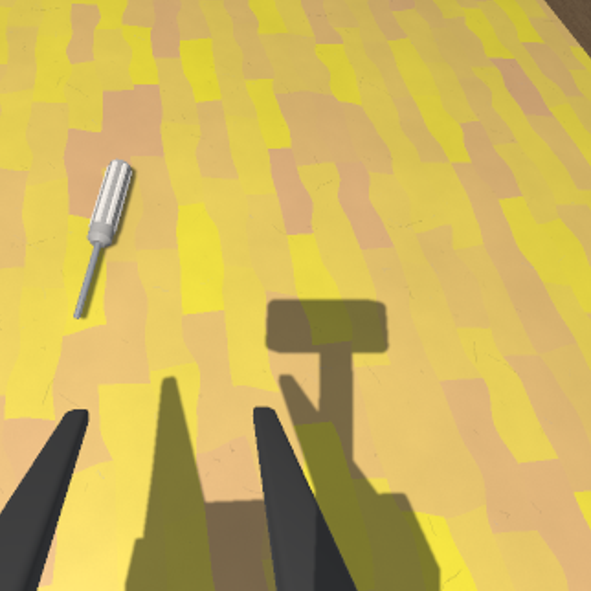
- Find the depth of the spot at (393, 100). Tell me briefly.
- The distance between the lens and the spot at (393, 100) is 37 cm.
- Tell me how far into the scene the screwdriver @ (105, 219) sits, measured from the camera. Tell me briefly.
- Seen from the camera, the screwdriver @ (105, 219) lies at a depth of 24.4 cm.
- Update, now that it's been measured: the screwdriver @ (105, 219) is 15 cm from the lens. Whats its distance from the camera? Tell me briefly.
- The z-distance from the camera to the screwdriver @ (105, 219) is 15 cm.
